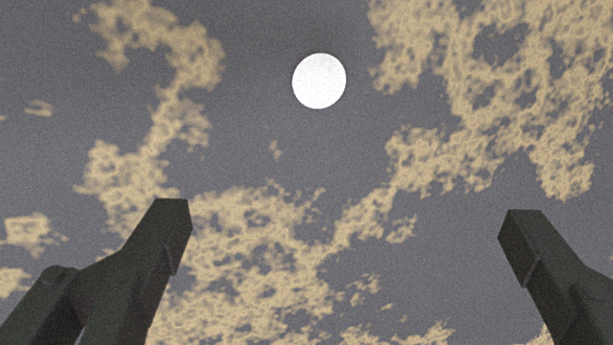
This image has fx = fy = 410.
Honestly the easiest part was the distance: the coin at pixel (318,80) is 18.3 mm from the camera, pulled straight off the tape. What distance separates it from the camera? I think there's been a mix-up: it looks like 18.3 centimeters, not 18.3 mm.
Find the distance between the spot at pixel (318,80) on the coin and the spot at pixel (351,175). 5.4 centimeters
